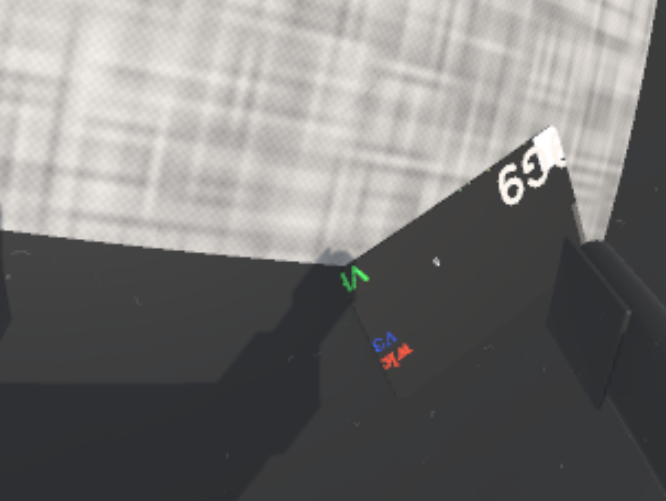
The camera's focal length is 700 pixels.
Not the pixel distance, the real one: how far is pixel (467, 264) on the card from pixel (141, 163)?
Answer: They're about 10.5 cm apart.
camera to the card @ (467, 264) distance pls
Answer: 21.6 cm, roughly.
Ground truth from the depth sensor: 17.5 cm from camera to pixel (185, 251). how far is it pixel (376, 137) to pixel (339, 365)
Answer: 6.8 cm
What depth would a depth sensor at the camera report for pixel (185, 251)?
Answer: The depth is 17.5 cm.
